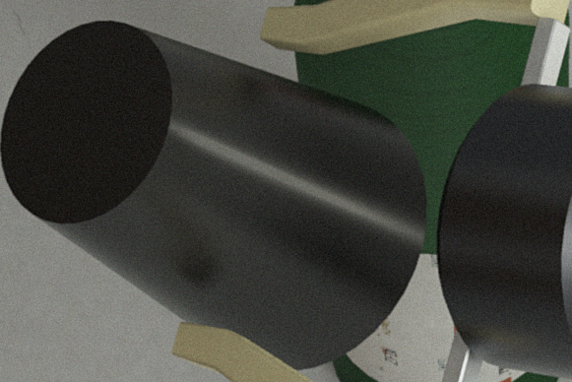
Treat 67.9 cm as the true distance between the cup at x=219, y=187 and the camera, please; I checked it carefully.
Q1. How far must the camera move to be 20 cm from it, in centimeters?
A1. 47.9 cm

